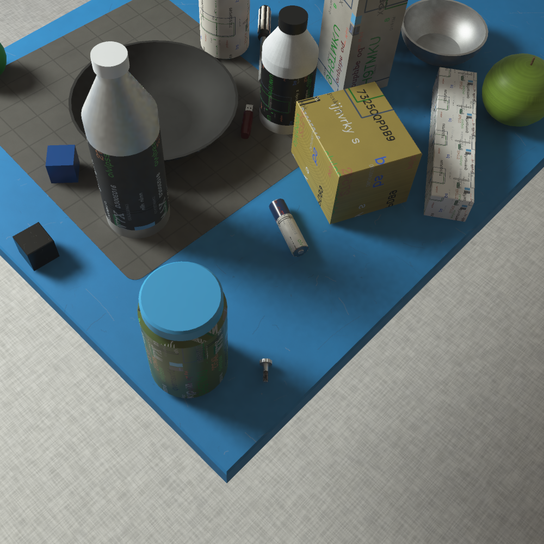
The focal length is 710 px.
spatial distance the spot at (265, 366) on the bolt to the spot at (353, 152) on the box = 0.231 meters.
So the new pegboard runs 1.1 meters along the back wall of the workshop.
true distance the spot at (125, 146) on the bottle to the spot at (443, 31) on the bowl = 0.509 meters.
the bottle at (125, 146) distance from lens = 0.625 meters.
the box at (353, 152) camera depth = 0.715 meters.
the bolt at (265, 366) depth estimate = 0.665 meters.
